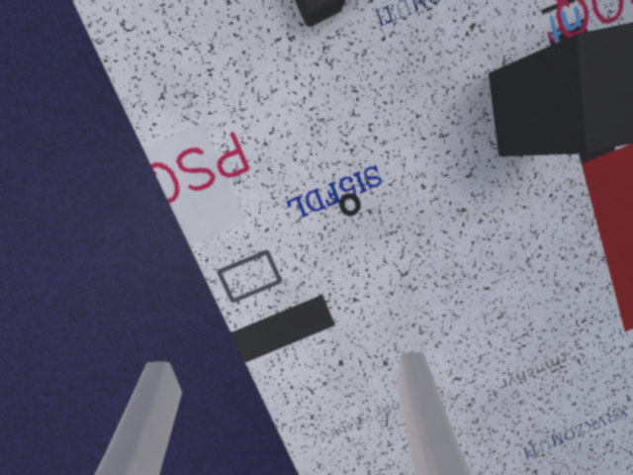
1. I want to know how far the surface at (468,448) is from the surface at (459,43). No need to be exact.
34 cm
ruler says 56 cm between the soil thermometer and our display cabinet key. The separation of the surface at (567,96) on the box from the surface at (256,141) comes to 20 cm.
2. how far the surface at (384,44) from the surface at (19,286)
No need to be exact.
97 cm
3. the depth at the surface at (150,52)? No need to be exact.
29 cm
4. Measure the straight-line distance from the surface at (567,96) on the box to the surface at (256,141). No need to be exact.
20 cm
